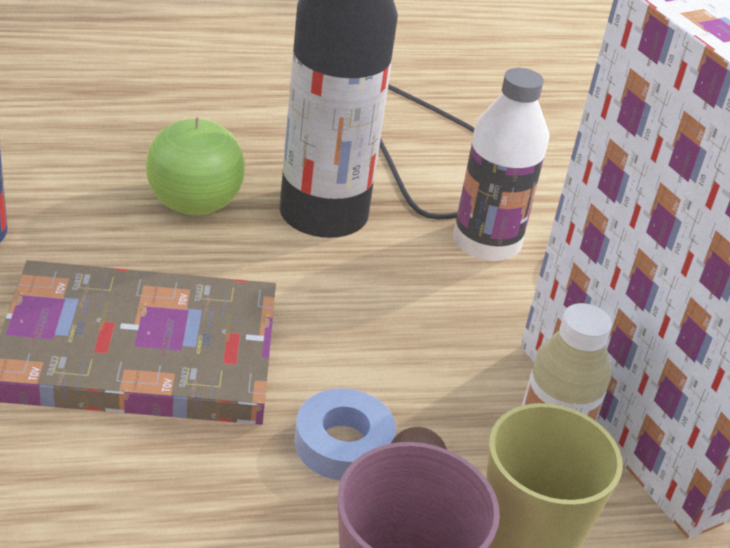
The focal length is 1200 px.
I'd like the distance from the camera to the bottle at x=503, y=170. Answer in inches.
36.5 inches
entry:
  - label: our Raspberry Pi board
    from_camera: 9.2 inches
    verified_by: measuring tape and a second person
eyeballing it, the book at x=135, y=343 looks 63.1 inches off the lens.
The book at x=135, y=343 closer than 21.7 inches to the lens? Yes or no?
No
